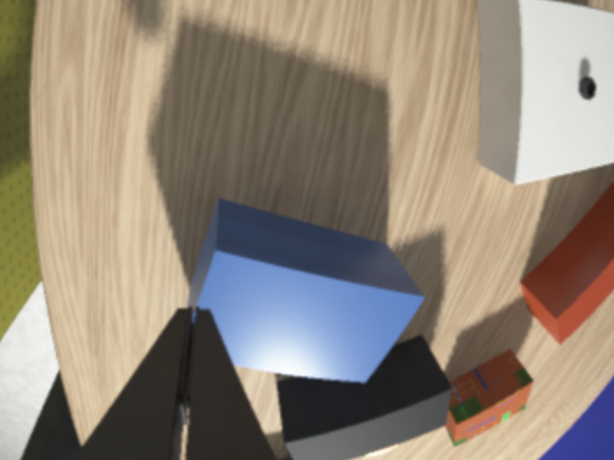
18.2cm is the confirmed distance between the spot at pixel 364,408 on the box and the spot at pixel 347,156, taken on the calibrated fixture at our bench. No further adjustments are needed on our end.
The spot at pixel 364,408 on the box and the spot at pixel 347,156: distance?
18.2cm
